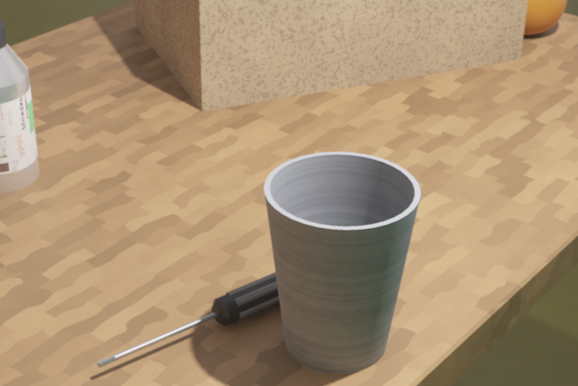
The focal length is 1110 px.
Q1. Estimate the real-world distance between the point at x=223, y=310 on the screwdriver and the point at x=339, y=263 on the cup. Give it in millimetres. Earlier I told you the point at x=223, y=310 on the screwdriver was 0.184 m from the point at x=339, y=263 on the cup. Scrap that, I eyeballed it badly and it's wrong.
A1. 102 millimeters

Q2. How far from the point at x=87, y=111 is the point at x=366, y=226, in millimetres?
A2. 401 millimeters

